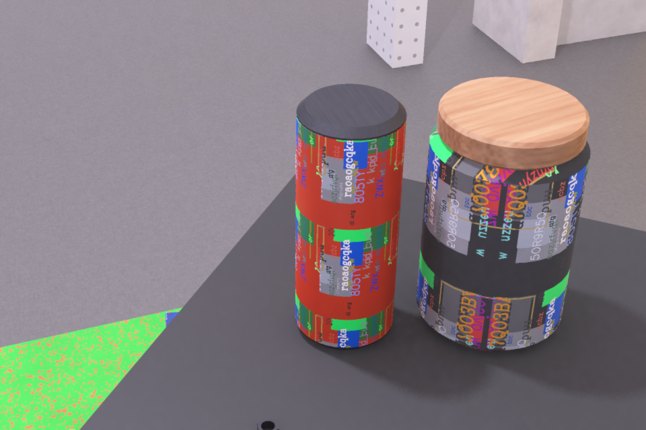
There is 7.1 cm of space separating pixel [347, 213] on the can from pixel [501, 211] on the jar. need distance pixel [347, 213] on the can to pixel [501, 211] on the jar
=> 7.1 cm
